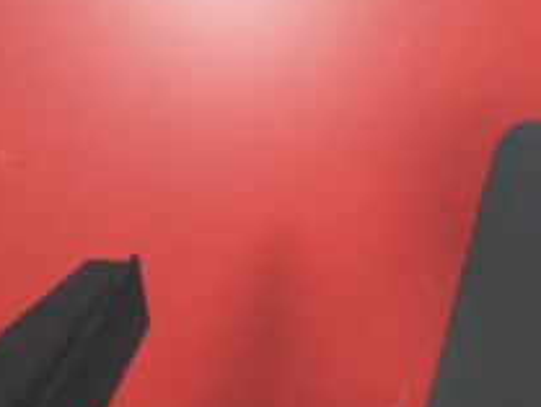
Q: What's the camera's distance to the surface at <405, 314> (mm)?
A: About 214 millimeters from the camera.
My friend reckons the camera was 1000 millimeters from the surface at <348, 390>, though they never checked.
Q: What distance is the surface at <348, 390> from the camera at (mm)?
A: Roughly 220 millimeters from the viewpoint.
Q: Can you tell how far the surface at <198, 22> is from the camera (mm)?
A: Approximately 201 millimeters.
